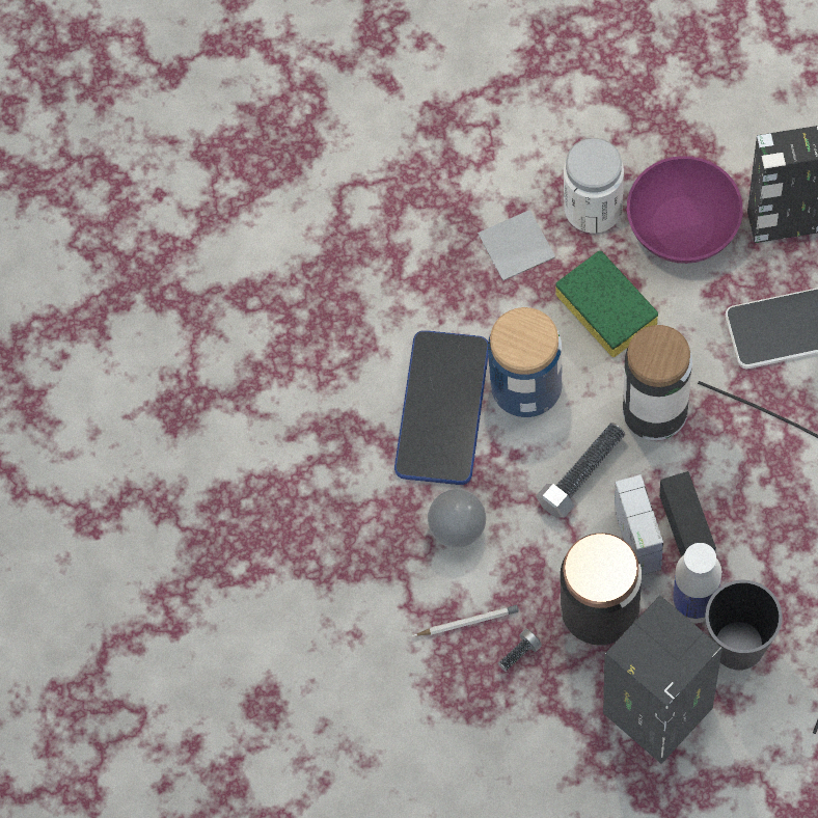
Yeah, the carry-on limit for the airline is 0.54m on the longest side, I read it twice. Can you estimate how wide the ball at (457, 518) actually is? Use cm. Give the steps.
Distance ≈ 268.1 cm
Edges: (428, 518), (485, 518)
Apparent size = 485 - 428 = 57 px
Focal length ≈ 2790 px
True size = distance × apparent size / focal length = 268.1 × 57 / 2790 = 5.5 cm
